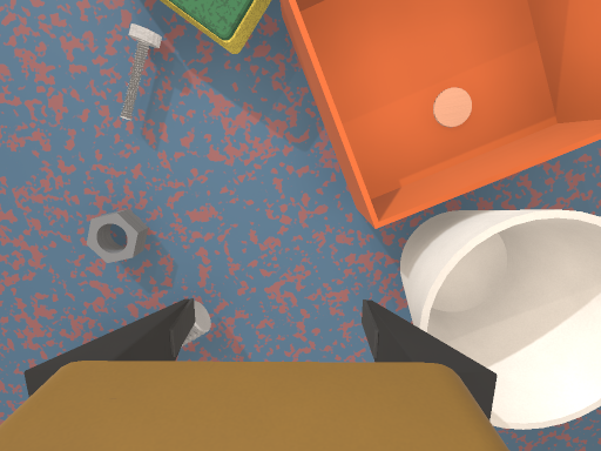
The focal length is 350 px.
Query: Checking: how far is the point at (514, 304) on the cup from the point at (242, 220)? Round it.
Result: approx 16 centimeters
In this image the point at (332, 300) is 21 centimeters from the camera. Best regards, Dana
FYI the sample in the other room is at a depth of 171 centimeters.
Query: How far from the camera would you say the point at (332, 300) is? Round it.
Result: The stated value is 21 centimeters.
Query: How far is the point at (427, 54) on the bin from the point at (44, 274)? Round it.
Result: Straight line: 25 centimeters.
